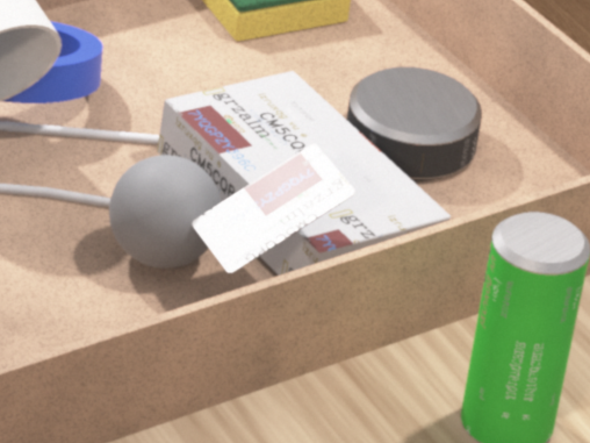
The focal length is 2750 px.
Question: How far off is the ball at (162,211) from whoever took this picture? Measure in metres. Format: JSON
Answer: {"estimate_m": 1.59}

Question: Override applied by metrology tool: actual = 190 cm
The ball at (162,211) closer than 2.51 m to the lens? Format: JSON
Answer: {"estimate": true}

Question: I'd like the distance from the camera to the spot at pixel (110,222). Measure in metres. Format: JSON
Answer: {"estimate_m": 1.93}

